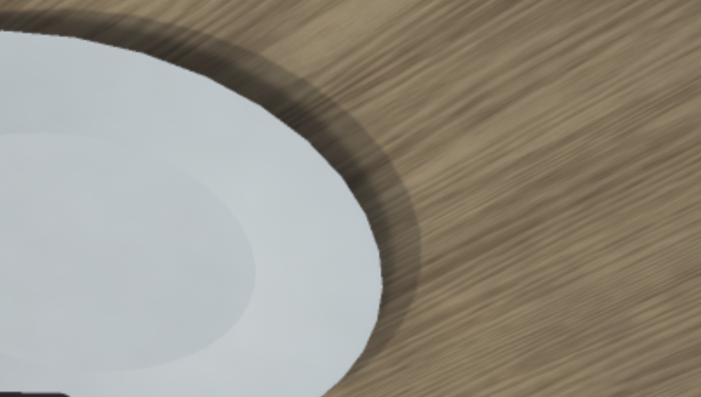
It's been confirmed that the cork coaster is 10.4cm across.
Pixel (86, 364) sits 48.5cm from the camera.
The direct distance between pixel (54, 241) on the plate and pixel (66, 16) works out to 10.4cm.
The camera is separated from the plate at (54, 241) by 43.1cm.
